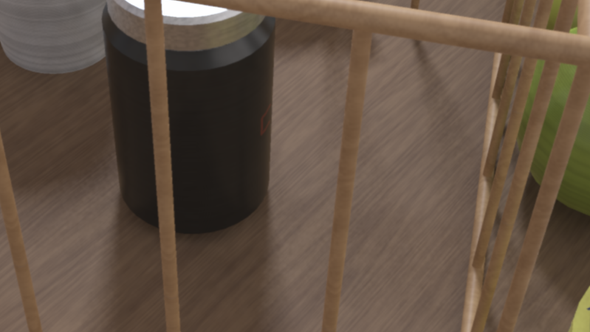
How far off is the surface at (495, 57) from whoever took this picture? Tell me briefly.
Somewhere near 50.7 cm.
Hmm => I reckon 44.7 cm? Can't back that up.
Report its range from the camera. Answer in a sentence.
I'd estimate 50.7 cm.
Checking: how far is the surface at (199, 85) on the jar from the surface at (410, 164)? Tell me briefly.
~13.2 cm
